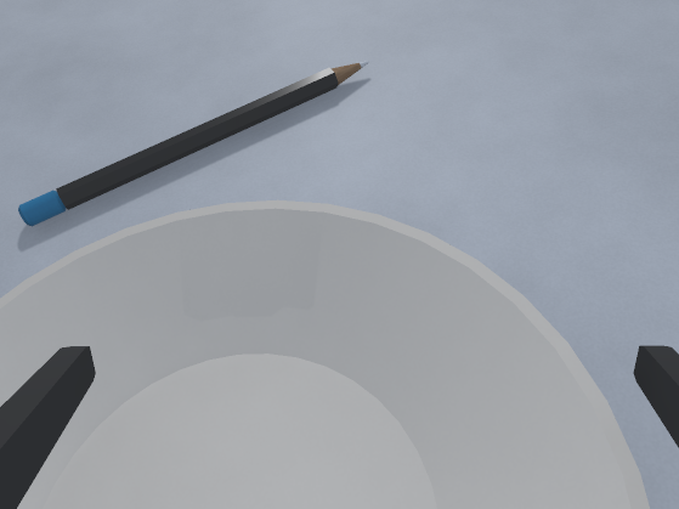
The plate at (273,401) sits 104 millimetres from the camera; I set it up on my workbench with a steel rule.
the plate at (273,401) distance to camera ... 104 millimetres.
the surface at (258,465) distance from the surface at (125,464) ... 23 millimetres.
